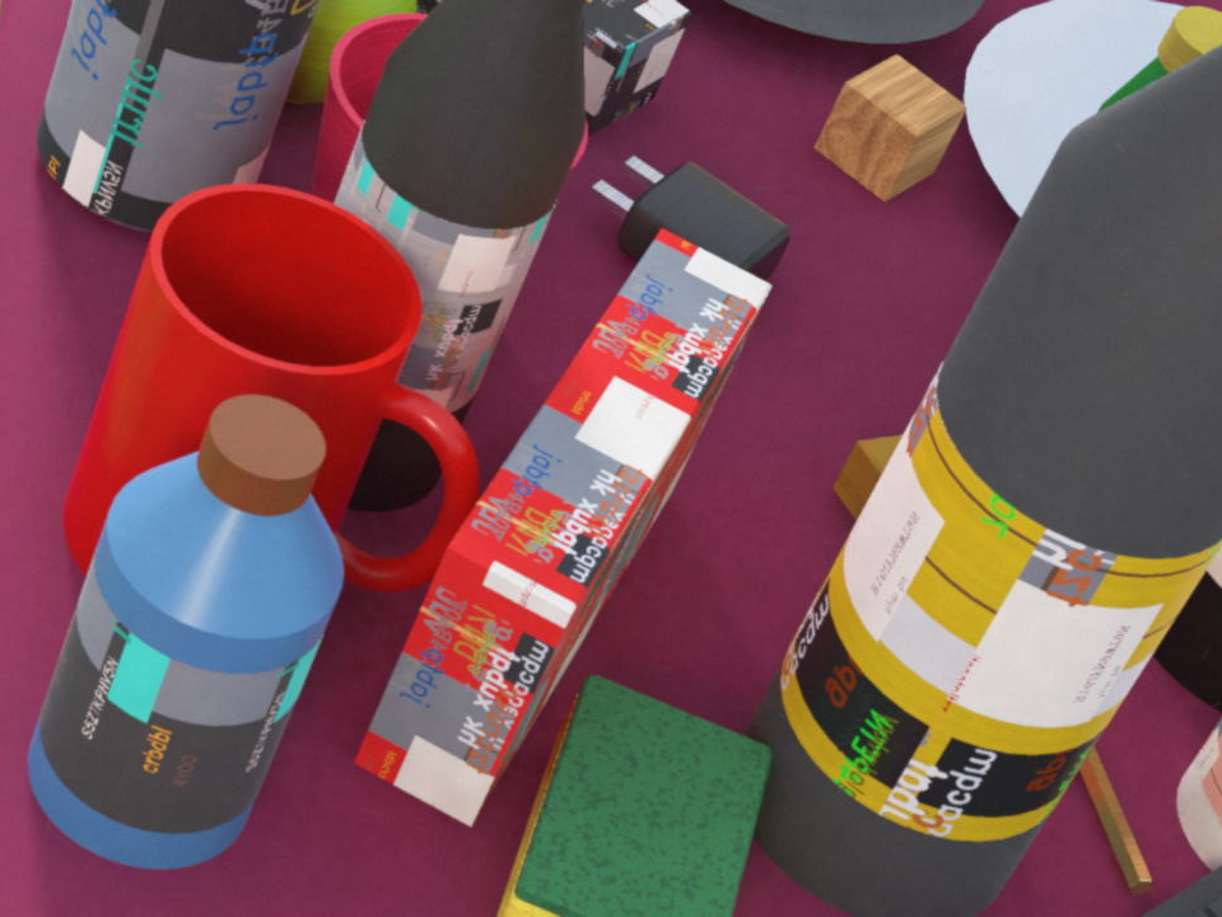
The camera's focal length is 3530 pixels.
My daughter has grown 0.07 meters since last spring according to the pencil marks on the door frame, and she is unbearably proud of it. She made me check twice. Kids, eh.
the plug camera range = 1.186 meters.
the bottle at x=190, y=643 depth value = 0.886 meters.
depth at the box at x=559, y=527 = 0.953 meters.
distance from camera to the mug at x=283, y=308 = 1.024 meters.
